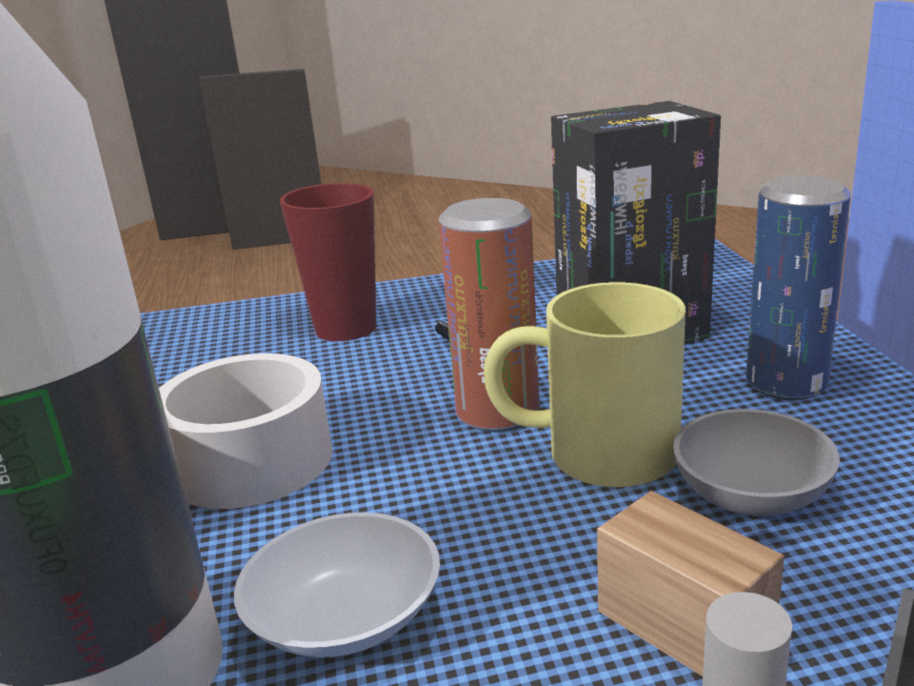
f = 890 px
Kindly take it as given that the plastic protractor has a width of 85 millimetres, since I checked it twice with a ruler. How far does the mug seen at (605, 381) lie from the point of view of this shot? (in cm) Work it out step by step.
Real size ≈ 11.0 cm
Edges: (484, 380), (682, 387)
Size in the image = √((682 - 484)² + (387 - 380)²) = 198 px
Distance from the camera = focal length · real size / size in the image = 890 · 11.0 / 198 = 49.4 cm
